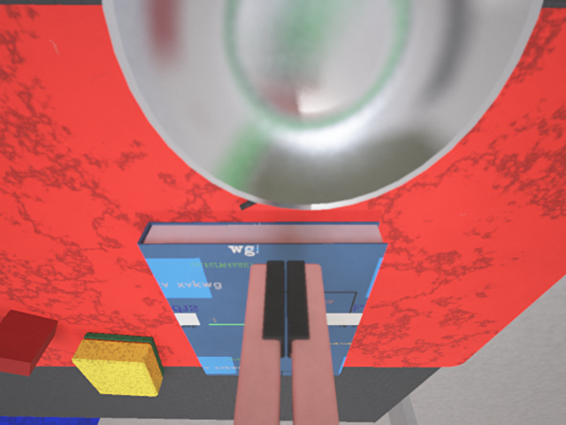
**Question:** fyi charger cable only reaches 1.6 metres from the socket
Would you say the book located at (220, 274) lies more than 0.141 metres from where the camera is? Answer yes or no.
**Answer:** Yes.

